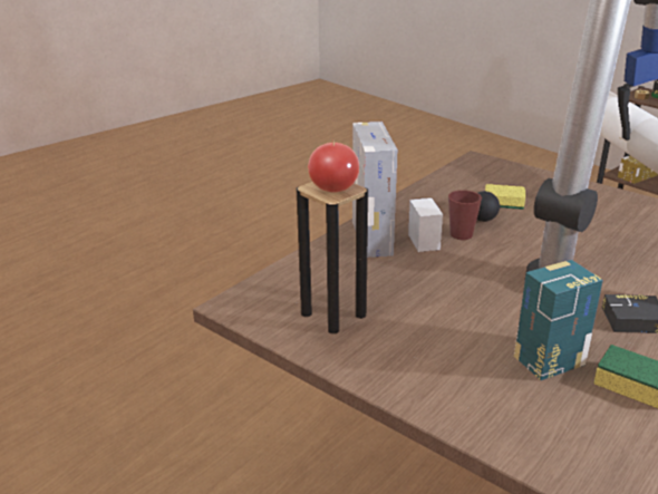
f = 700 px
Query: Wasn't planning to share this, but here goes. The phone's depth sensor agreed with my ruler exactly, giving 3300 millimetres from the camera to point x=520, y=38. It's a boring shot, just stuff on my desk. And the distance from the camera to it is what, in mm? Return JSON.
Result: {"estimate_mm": 3300}
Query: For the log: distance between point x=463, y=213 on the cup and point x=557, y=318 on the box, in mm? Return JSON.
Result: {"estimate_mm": 361}
